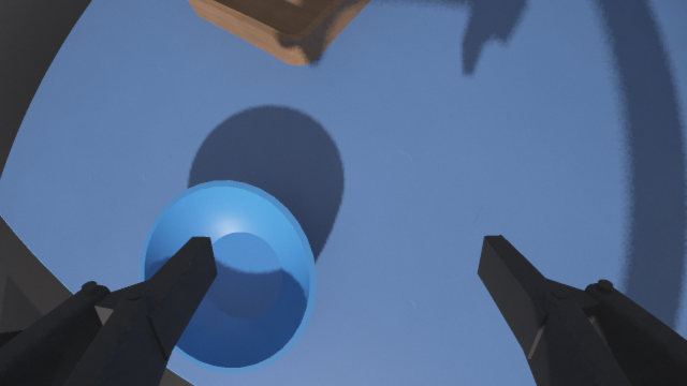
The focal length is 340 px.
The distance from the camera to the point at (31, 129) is 210 mm.
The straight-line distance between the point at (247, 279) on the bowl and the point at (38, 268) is 1500 mm.
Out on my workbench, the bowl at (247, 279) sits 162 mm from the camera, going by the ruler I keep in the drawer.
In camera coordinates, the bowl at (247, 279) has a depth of 162 mm.
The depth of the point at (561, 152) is 168 mm.
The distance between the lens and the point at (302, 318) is 132 mm.
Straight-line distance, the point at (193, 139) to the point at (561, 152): 217 mm.
